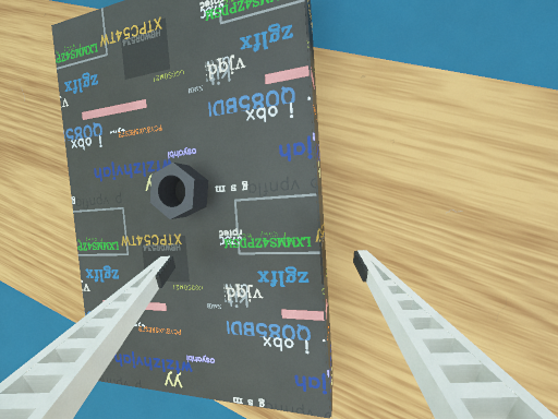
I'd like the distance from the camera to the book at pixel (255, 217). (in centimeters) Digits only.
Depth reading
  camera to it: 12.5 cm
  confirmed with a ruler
12.5
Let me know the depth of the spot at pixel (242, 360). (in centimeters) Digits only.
13.3
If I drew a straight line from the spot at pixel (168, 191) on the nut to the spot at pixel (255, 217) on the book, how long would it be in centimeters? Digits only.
5.2
